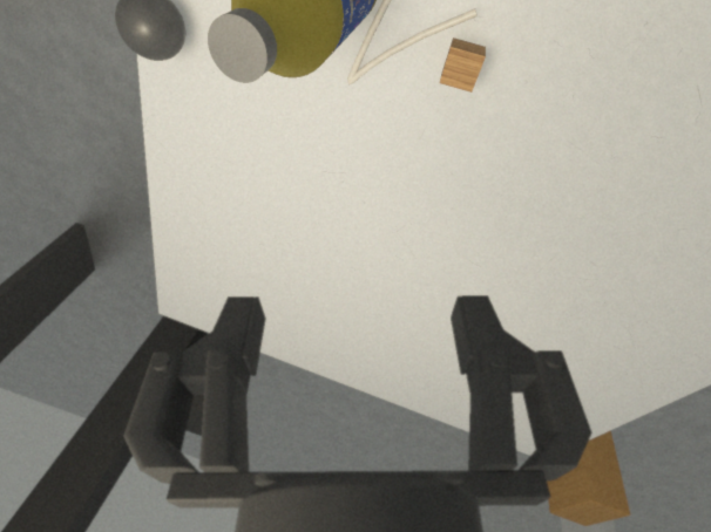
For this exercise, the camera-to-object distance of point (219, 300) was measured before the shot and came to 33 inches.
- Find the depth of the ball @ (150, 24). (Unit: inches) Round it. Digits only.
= 16
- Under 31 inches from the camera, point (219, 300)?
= No
